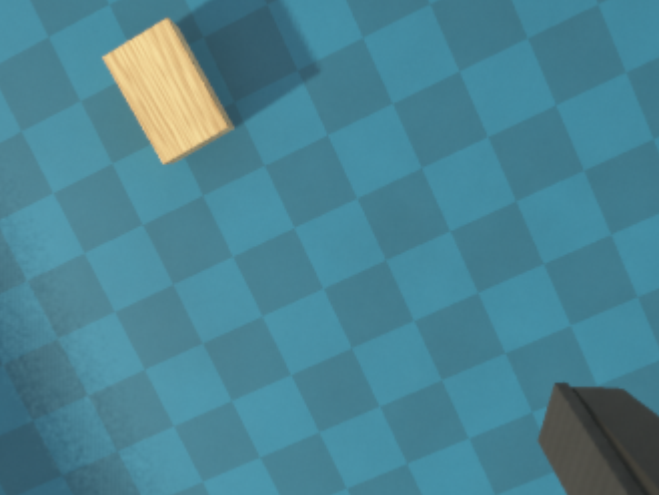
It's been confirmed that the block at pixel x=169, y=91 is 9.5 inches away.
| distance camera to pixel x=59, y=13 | 10.1 inches. |
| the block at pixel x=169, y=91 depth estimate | 9.5 inches. |
